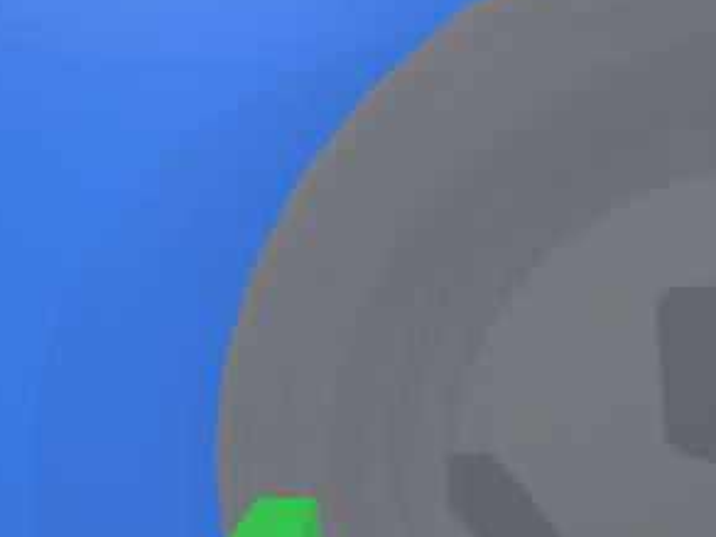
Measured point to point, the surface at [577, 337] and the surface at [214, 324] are 0.078 metres apart.
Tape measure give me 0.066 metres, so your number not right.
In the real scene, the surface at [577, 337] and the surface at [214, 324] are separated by 0.066 metres, point to point.
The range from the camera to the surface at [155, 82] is 0.129 metres.
